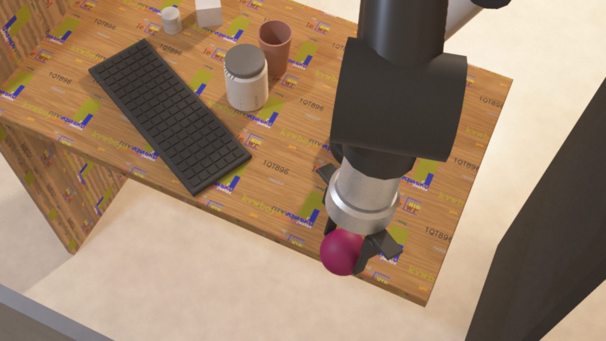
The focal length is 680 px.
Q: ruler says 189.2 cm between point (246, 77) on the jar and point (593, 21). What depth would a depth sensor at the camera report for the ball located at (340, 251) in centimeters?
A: That's 90.3 centimetres.
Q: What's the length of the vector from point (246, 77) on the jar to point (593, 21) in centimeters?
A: Straight line: 189.2 centimetres.
